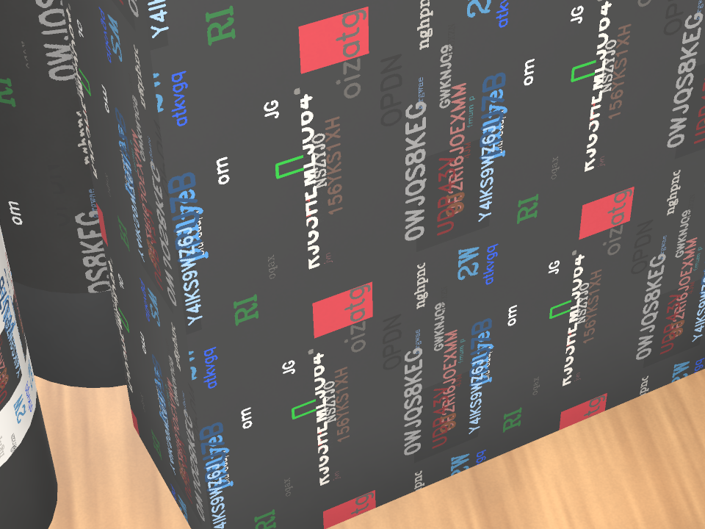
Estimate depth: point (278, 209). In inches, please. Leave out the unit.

13.7

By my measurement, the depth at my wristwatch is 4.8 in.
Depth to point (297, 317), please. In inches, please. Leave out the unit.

14.7

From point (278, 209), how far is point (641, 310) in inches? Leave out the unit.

5.5

